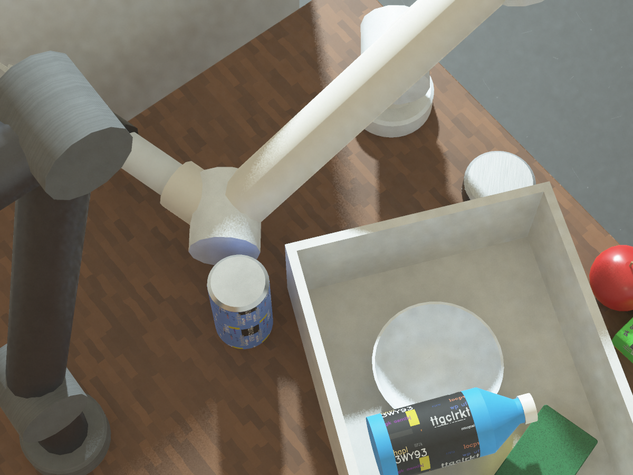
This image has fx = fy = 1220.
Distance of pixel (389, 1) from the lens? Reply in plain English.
254.1 centimetres or so.
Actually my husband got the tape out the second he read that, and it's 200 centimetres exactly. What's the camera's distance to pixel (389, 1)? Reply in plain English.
The camera is 200 centimetres from pixel (389, 1).
